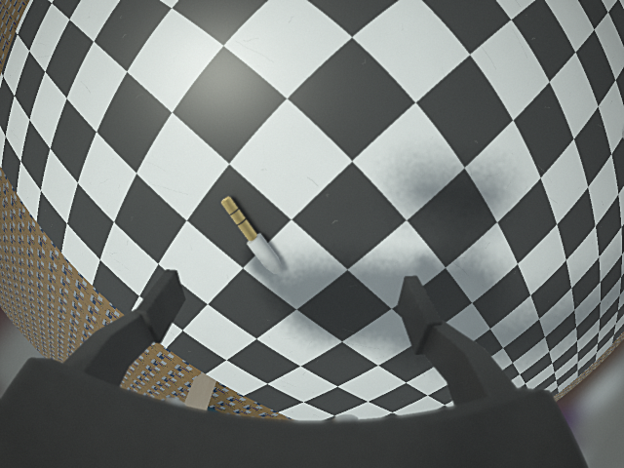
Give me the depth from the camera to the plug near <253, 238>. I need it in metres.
0.154 m
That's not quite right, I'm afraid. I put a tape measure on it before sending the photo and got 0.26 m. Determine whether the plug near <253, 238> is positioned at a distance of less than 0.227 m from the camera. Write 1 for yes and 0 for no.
0
